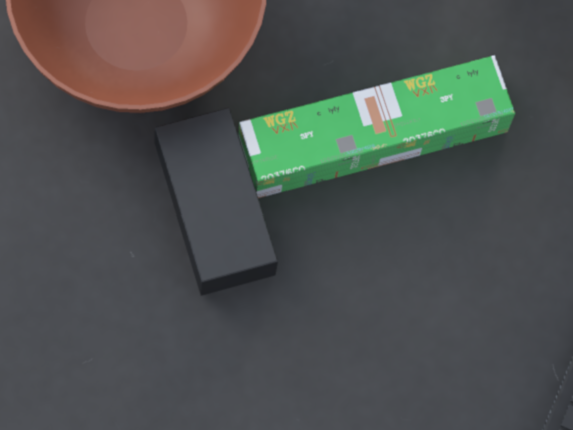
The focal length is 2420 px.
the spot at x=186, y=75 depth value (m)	1.74
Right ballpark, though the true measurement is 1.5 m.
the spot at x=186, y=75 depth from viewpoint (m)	1.5
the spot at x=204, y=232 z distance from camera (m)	1.45
